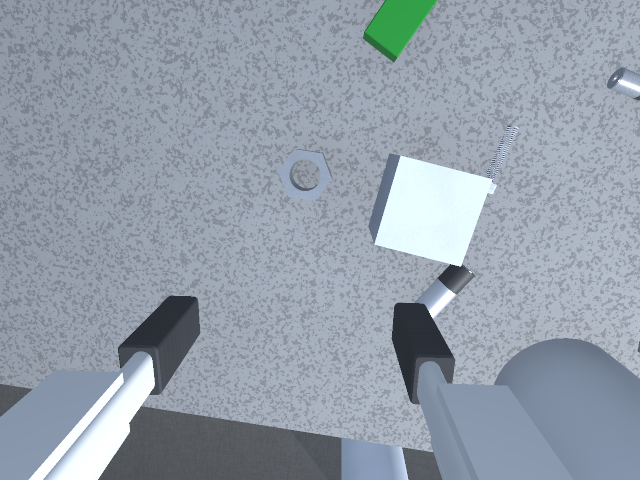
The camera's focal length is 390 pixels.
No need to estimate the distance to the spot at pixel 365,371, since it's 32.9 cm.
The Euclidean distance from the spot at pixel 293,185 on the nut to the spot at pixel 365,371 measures 17 cm.
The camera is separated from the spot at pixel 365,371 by 32.9 cm.
